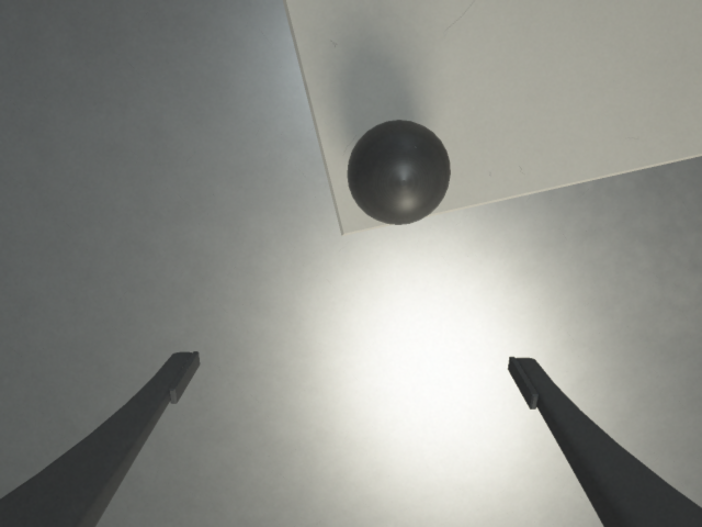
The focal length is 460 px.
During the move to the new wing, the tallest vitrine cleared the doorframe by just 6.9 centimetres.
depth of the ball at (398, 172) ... 22.7 centimetres
